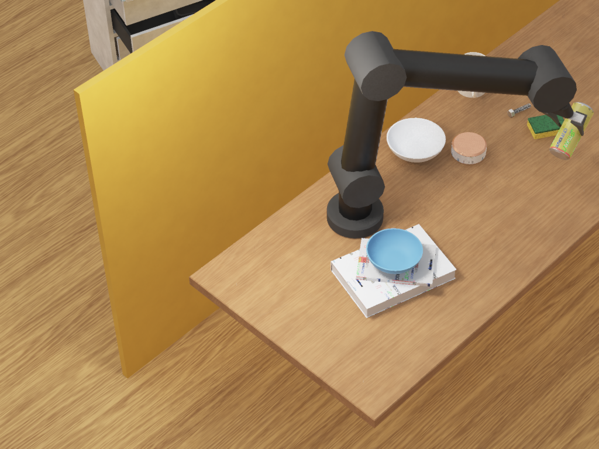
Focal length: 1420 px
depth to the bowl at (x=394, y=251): 10.5 ft
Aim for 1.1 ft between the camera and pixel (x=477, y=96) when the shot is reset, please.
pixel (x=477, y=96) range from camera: 11.9 ft
